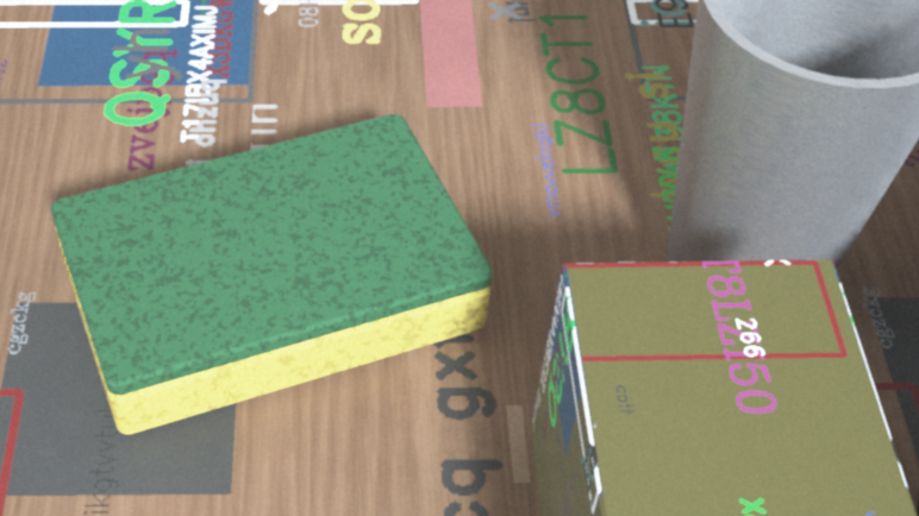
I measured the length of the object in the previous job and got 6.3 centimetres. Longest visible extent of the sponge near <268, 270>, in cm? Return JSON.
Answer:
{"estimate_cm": 10.9}
